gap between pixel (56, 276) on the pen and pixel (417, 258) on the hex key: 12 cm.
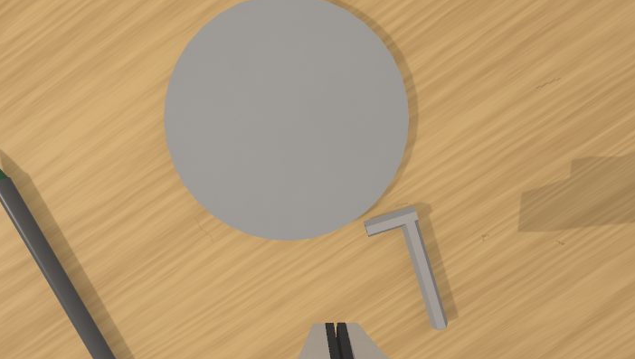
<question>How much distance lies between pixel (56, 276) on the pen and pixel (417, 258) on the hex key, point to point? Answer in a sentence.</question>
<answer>I get 12 cm.</answer>
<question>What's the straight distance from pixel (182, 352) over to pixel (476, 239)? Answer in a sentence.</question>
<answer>I get 11 cm.</answer>
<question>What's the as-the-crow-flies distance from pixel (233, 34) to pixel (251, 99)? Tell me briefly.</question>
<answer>2.1 cm</answer>
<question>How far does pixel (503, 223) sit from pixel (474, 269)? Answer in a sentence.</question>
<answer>I get 1.8 cm.</answer>
